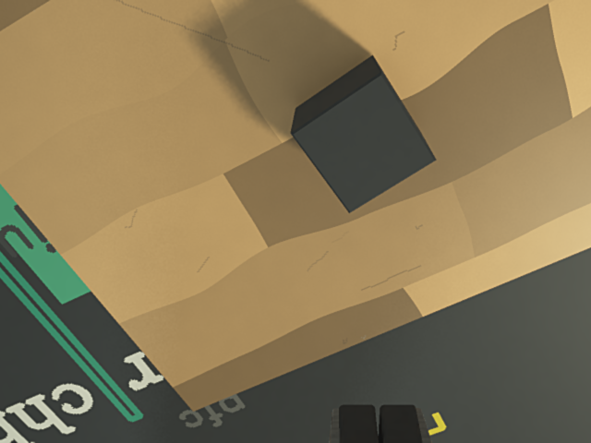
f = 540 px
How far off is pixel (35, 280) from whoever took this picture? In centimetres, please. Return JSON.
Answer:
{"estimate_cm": 27}
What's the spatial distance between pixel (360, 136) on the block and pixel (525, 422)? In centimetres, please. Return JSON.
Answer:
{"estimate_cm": 21}
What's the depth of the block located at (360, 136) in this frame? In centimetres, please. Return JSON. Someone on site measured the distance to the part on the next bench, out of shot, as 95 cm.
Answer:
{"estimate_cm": 19}
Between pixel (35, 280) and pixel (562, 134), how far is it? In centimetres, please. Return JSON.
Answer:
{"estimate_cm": 25}
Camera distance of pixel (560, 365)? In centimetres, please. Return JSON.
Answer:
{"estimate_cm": 27}
